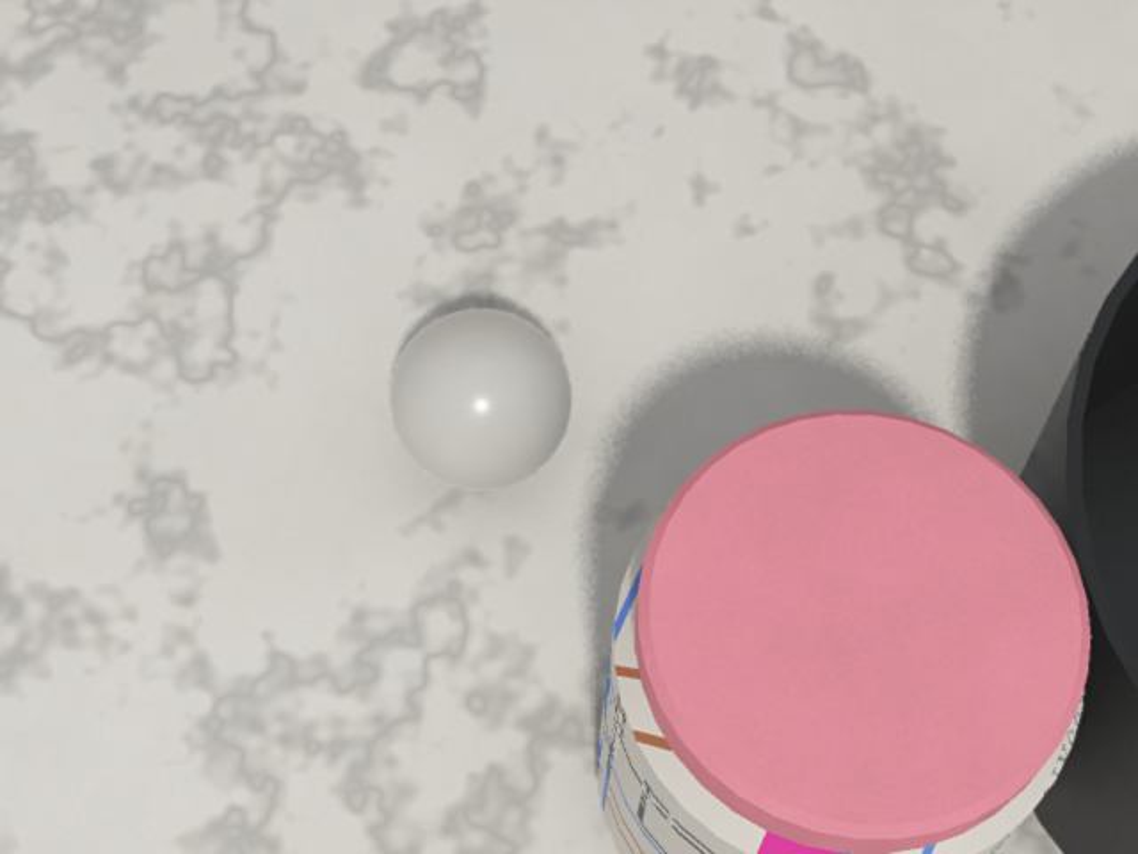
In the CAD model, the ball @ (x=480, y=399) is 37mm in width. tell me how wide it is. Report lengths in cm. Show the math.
True size ≈ 3.7 cm, as given
There's nothing to calculate: the width is 3.7 cm.
